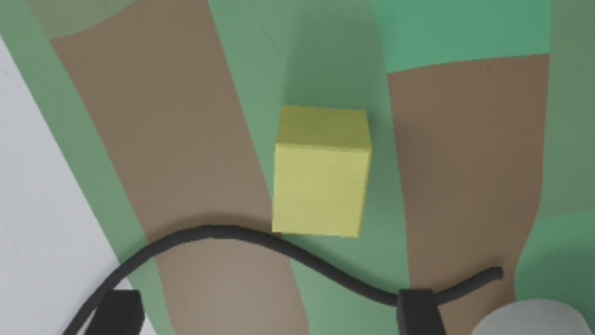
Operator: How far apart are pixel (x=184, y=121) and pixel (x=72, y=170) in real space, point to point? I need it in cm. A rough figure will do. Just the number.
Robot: 5
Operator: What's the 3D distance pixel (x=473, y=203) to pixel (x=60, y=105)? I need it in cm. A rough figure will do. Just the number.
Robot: 16
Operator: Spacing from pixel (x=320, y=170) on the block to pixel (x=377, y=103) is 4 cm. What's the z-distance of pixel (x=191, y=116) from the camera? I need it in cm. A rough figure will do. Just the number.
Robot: 21
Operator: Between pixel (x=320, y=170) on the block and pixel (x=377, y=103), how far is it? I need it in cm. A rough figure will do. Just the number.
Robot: 4
